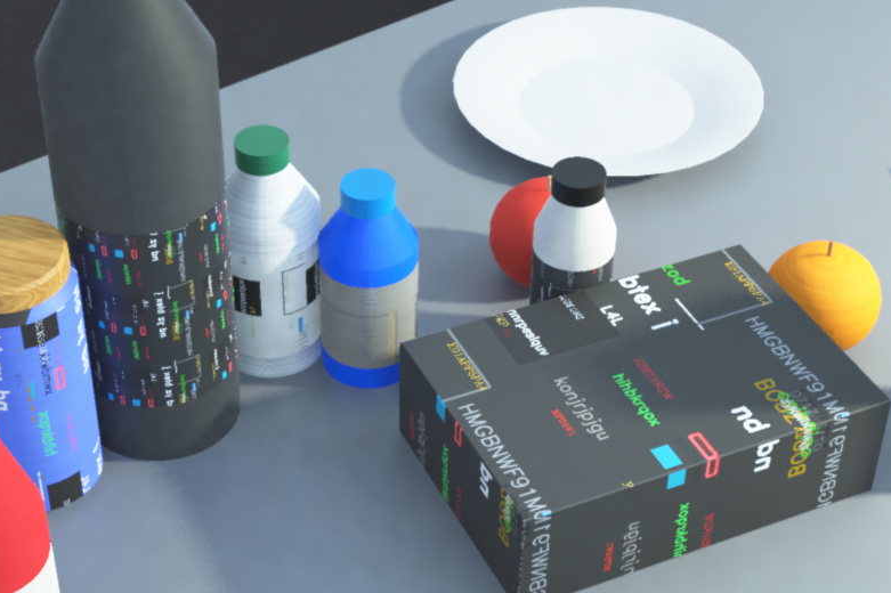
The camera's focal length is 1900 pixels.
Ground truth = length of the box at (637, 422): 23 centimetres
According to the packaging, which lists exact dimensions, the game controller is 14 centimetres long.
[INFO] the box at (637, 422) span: 23 centimetres
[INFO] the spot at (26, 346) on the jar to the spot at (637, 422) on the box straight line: 31 centimetres
